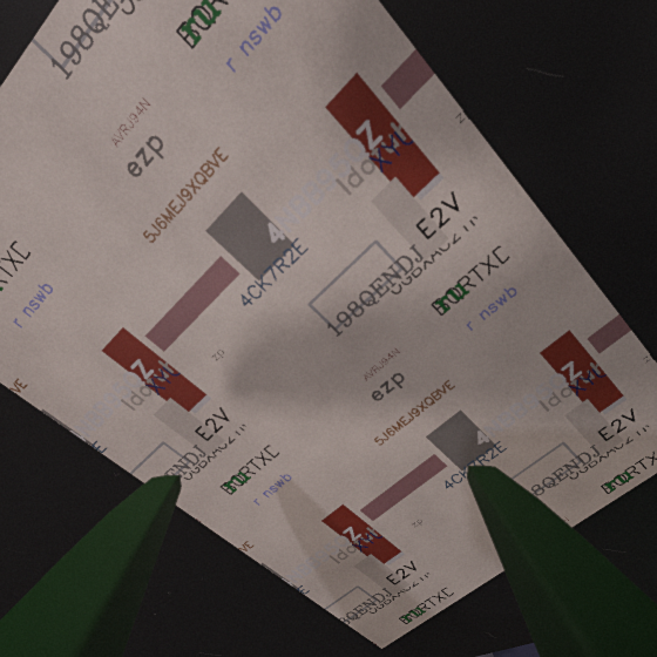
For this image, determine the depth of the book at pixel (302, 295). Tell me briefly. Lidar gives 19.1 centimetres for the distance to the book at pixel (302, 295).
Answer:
19.1 centimetres, going by the figure you gave.
